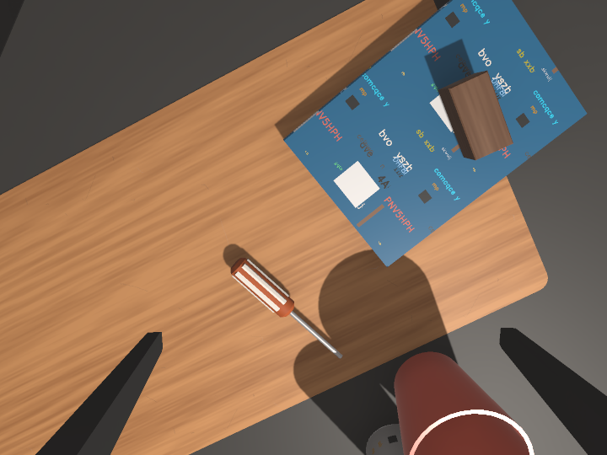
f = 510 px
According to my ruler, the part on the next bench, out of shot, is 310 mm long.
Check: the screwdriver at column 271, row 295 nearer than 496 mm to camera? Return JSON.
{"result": true}
